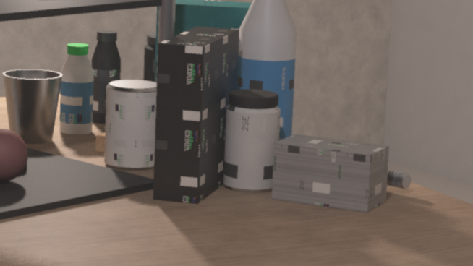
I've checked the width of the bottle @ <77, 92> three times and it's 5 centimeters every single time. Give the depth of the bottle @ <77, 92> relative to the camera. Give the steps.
True size ≈ 5.0 cm (your figure)
Endpoints: (61, 88), (92, 89)
Size in pixels = √((92 − 61)² + (89 − 88)²) = 31 px
Focal length ≈ 1880 px
Distance = focal length × true size ÷ size in pixels = 1880 × 5.0 ÷ 31 = 303.2 cm
